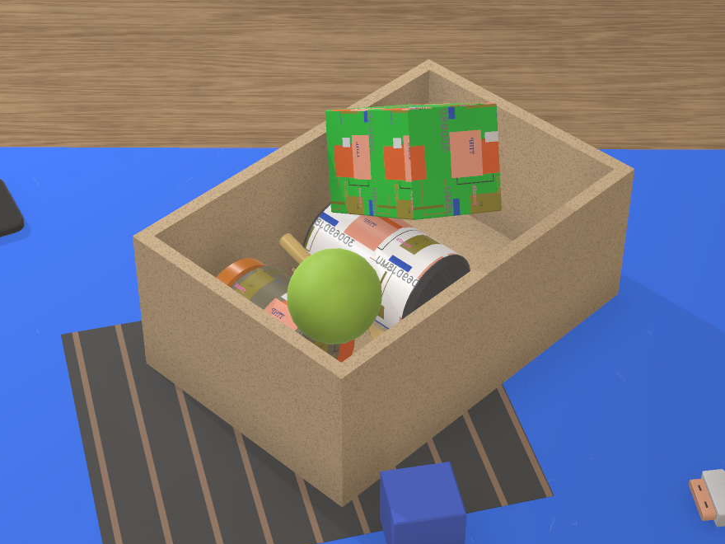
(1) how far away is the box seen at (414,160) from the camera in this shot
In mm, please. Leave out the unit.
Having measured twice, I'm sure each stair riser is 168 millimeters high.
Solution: 1182
